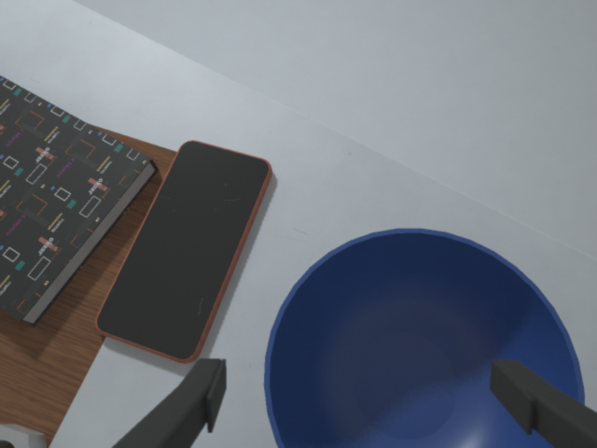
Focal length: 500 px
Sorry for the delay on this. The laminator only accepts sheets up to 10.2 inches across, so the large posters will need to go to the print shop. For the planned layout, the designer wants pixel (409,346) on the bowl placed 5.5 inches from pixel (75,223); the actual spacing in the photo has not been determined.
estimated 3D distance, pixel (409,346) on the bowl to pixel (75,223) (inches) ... 9.8
